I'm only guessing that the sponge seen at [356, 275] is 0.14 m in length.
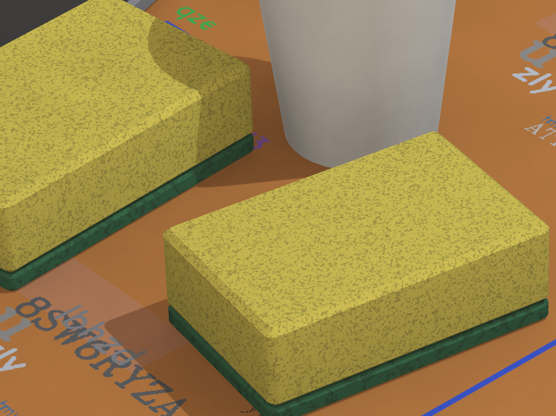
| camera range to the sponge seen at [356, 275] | 0.993 m |
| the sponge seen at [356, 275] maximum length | 0.105 m |
